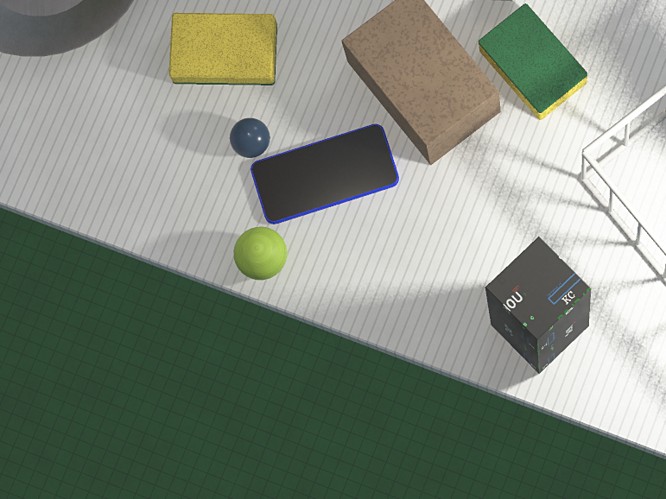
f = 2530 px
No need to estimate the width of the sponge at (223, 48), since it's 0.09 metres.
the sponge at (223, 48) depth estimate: 3.14 metres
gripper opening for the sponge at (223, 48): 0.09 metres
